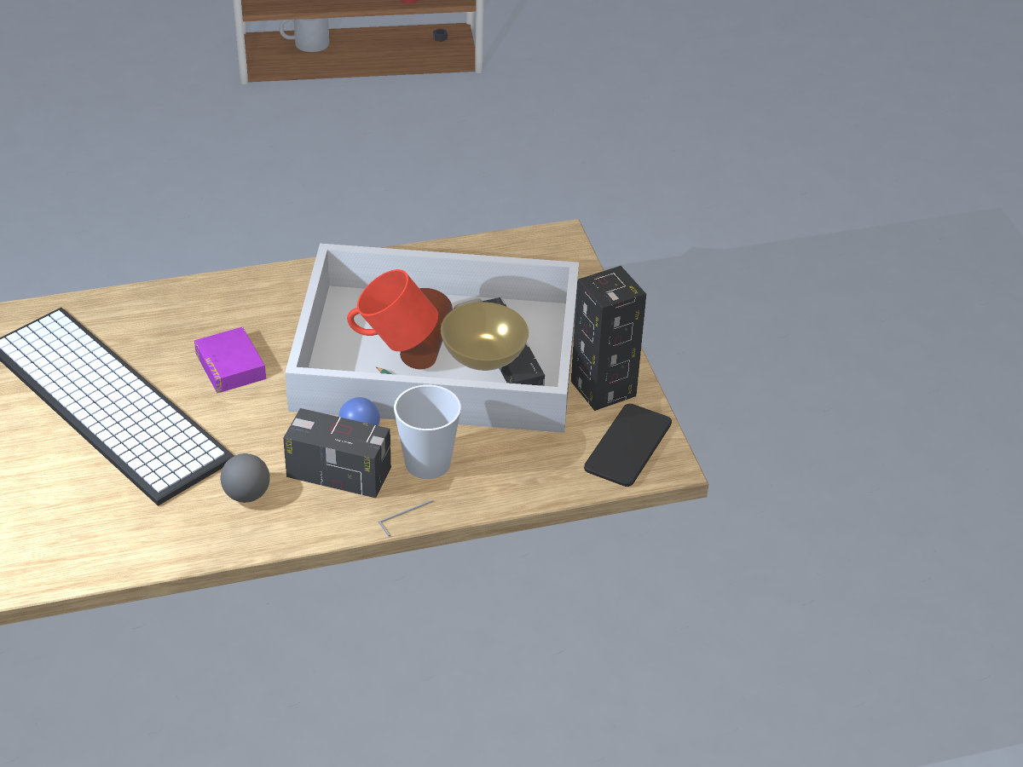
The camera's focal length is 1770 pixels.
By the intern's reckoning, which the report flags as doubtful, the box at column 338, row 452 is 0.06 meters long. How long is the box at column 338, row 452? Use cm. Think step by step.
Depth ≈ 242.9 cm
Edges: (283, 440), (390, 465)
Apparent size = √((390 − 283)² + (465 − 440)²) = 110 px
Real size = depth × apparent size ÷ focal length = 242.9 × 110 ÷ 1770 = 15.1 cm
